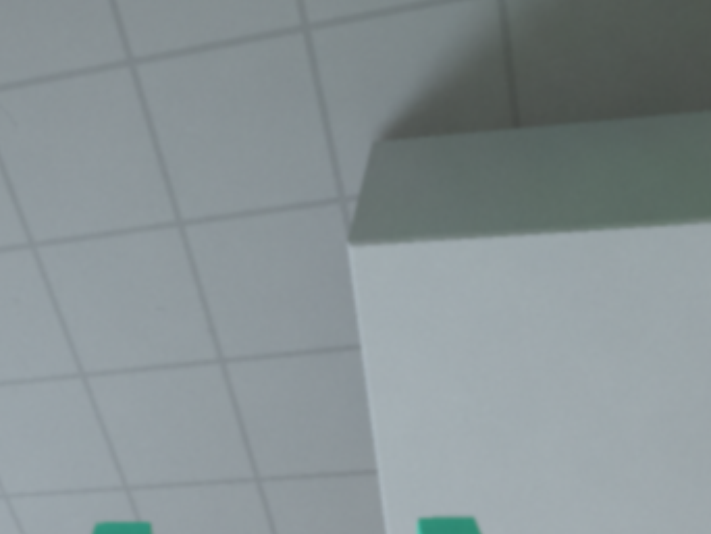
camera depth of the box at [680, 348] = 215mm.
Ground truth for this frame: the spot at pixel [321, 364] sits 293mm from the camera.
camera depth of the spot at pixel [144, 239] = 280mm.
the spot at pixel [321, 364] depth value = 293mm.
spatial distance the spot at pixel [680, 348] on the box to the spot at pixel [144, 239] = 141mm.
